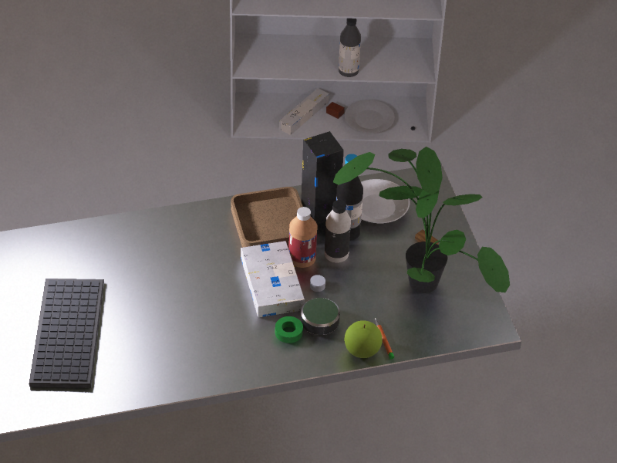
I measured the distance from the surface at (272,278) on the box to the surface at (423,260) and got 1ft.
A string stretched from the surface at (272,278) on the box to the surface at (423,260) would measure 1ft.
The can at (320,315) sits 10.4ft from the camera.
